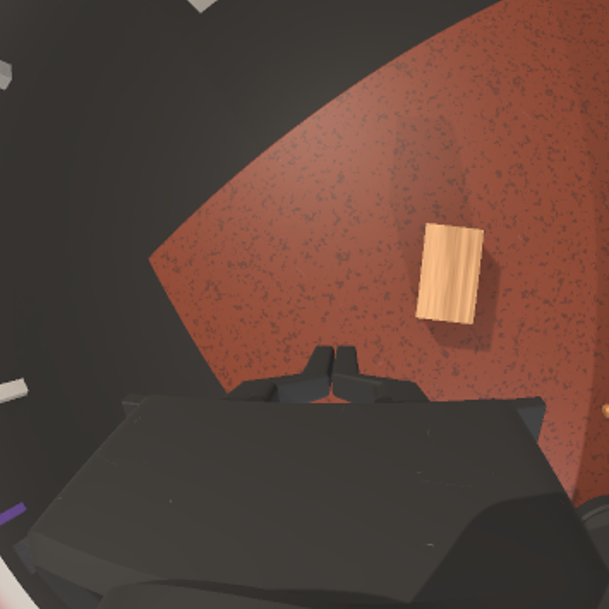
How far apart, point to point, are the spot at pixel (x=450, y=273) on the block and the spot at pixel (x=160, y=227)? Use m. 1.164 m
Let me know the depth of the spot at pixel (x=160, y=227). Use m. 1.215 m
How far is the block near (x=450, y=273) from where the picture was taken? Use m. 0.243 m
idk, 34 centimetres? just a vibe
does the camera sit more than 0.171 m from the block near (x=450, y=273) yes
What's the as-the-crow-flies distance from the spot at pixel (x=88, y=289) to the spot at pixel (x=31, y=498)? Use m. 1.6 m
